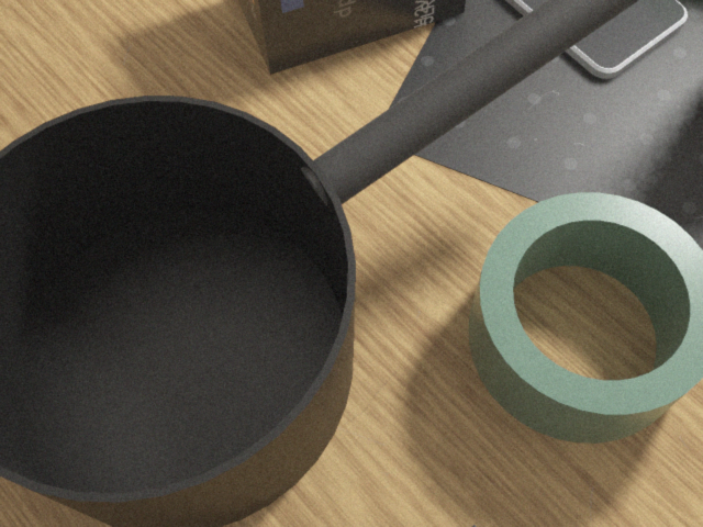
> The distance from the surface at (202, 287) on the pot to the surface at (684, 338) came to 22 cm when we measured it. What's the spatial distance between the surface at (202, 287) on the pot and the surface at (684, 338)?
22 cm
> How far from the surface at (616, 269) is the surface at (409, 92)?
~14.8 cm
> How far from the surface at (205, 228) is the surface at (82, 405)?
~10.4 cm
